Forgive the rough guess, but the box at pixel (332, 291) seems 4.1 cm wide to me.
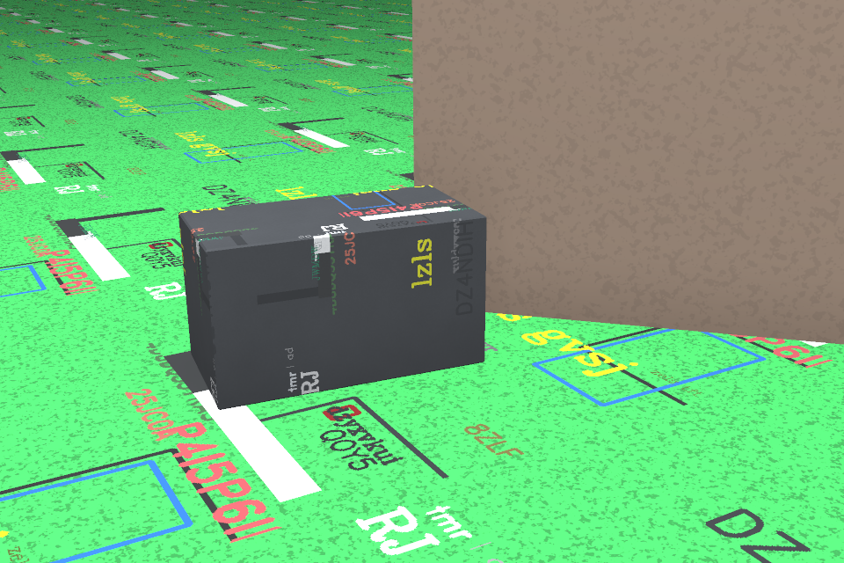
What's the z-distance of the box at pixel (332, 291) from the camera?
42.6 cm
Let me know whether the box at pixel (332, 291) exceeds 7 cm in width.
yes
